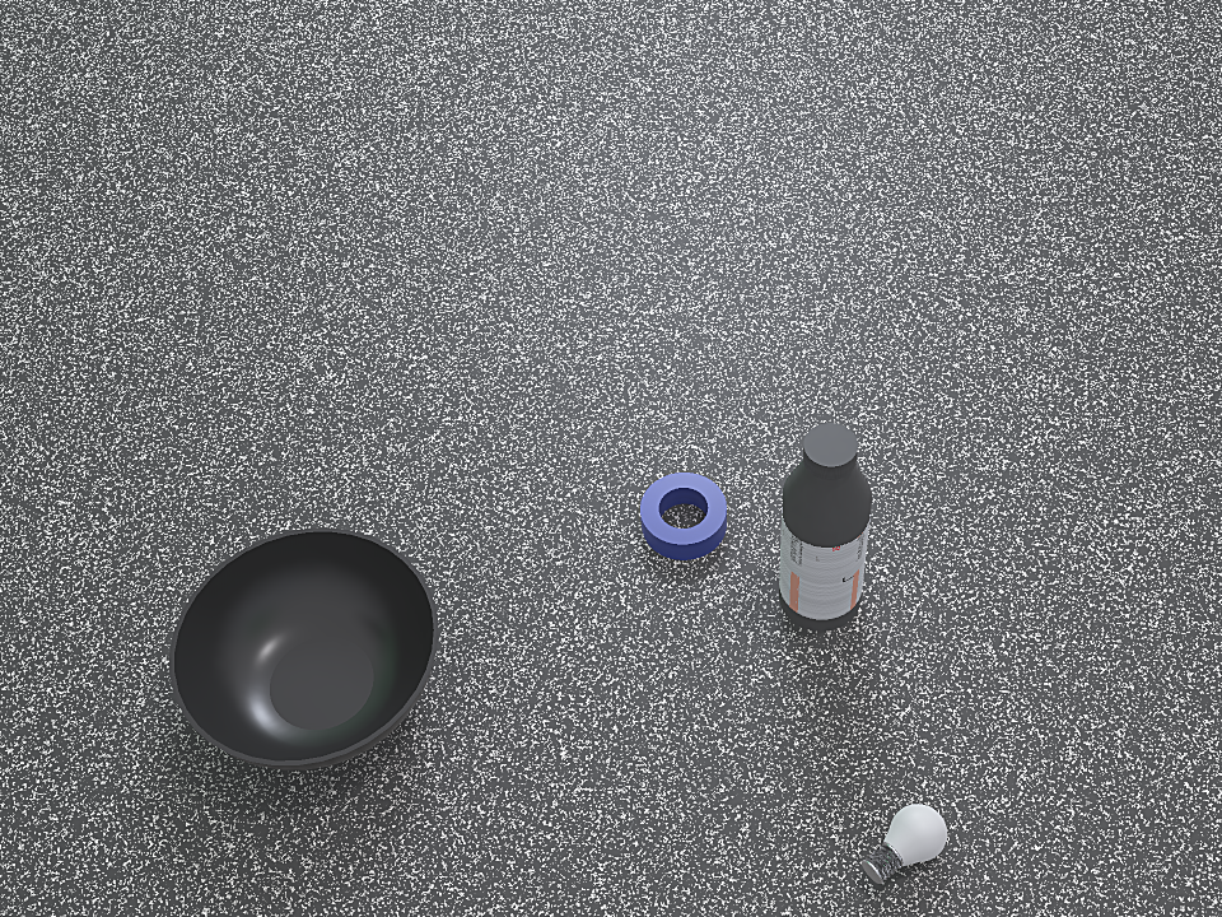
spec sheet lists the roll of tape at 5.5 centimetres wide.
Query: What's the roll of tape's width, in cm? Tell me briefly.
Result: 5.5 centimetres wide.
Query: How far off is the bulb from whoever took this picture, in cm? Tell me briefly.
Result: The depth is 95.6 centimetres.
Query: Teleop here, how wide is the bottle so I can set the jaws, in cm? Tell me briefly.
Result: 5.1 centimetres
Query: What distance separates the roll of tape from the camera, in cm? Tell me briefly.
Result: It's 112.2 centimetres away.
